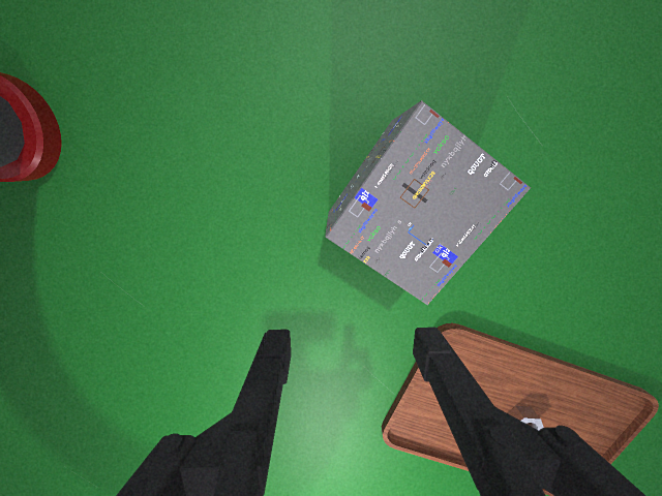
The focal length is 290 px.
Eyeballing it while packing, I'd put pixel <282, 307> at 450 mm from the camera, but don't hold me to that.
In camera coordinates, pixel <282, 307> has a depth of 310 mm.
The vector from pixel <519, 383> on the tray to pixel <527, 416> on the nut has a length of 35 mm.
